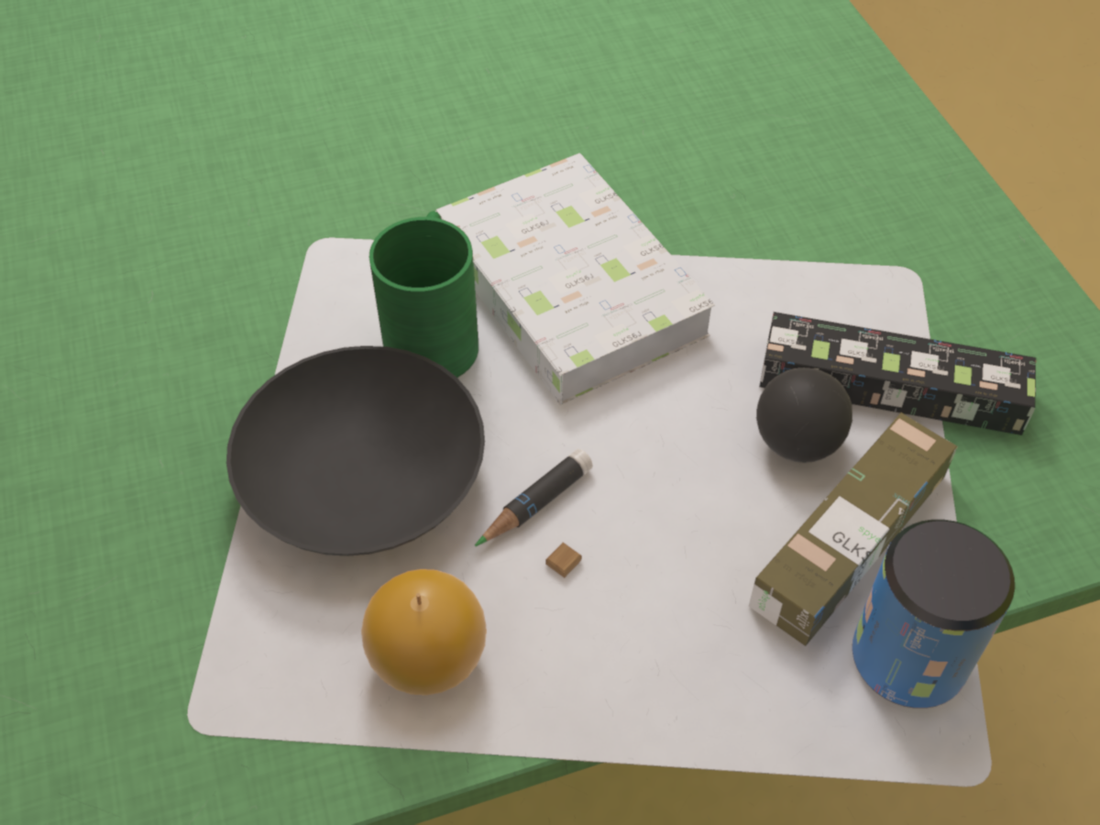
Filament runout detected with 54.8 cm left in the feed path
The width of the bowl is 17.5 cm.
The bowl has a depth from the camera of 92 cm.
